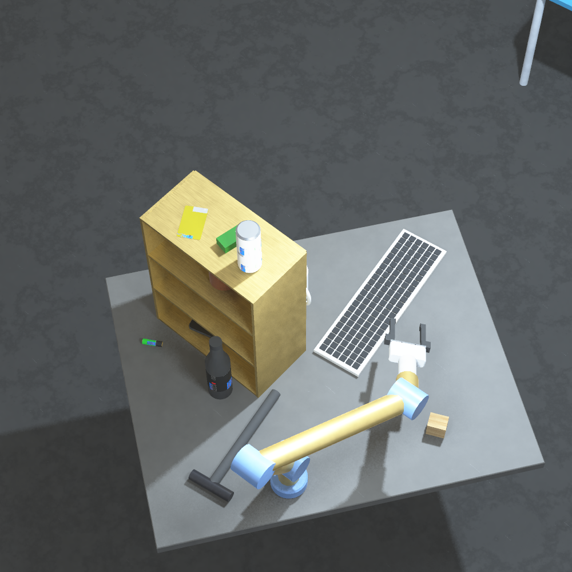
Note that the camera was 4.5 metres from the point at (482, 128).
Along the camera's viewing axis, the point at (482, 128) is 4.5 metres out.
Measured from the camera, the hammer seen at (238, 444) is 3.16 metres away.
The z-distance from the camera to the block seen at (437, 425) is 3.17 metres.
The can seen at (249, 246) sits 2.83 metres from the camera.
